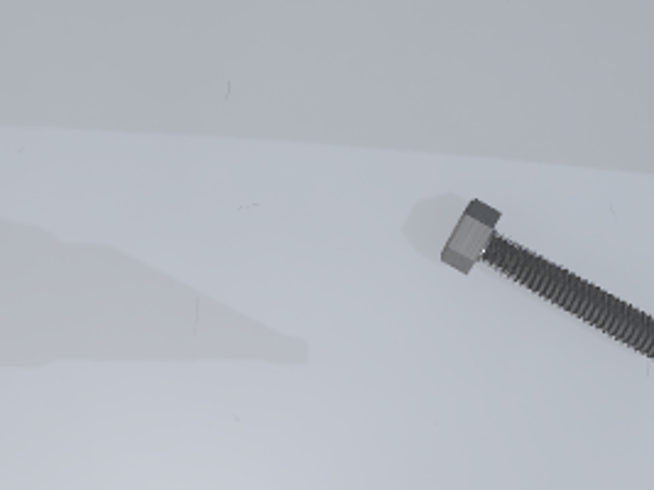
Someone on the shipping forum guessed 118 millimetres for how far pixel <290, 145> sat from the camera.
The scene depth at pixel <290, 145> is 238 millimetres.
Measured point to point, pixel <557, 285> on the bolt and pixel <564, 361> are 29 millimetres apart.
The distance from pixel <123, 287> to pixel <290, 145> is 71 millimetres.
